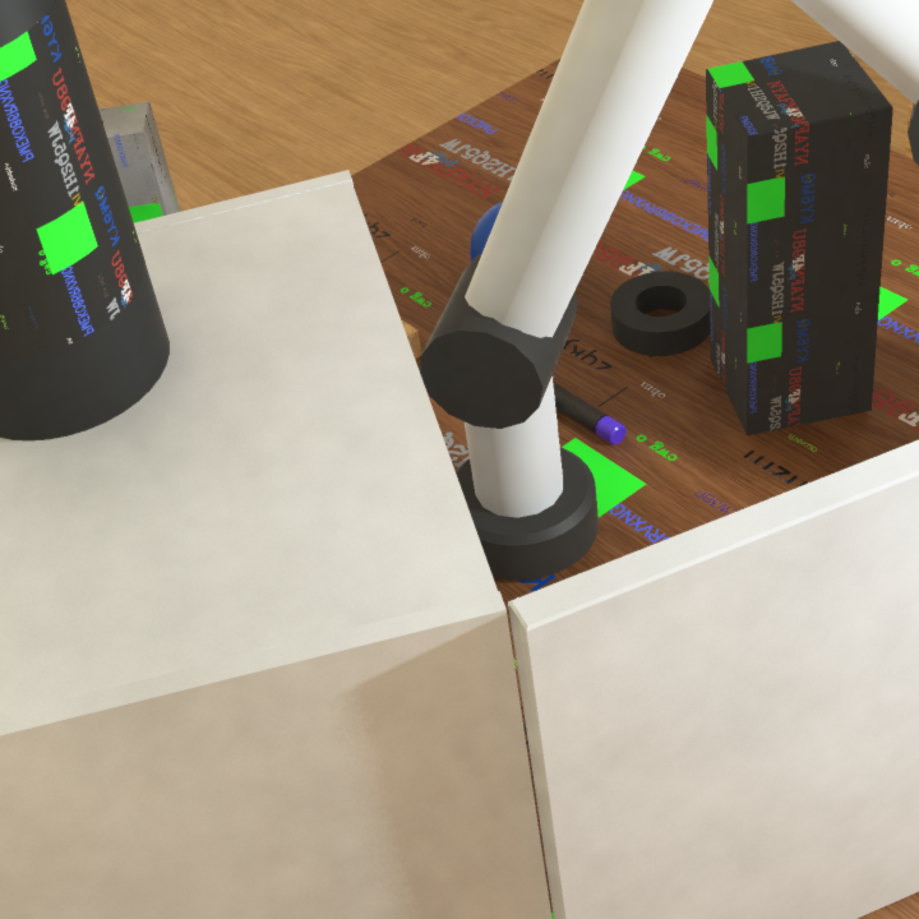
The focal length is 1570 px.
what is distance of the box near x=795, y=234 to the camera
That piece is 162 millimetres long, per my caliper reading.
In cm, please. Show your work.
Physical size = 16.2 cm, as given
Opposite edges: (798, 51), (805, 423)
Size in pixels = √((805 − 798)² + (423 − 51)²) = 372 px
Distance = focal length × physical size ÷ size in pixels = 1570 × 16.2 ÷ 372 = 68.4 cm
